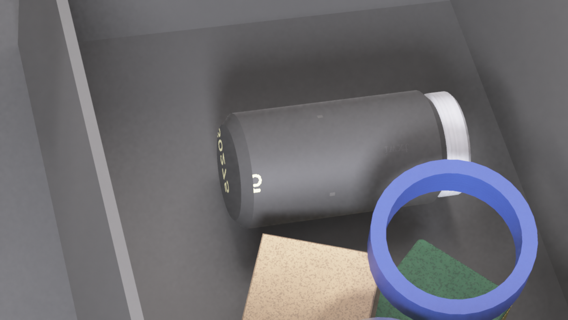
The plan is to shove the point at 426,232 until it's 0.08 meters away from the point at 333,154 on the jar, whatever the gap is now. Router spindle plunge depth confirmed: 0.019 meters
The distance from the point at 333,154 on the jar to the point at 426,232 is 0.09 meters.
